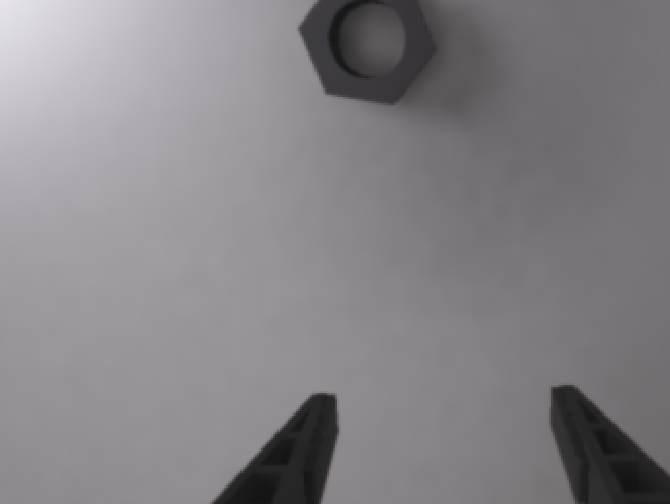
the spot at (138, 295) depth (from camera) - 27.7 cm
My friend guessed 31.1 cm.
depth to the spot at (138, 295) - 27.7 cm
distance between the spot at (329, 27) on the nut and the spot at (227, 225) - 8.6 cm
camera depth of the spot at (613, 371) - 25.2 cm
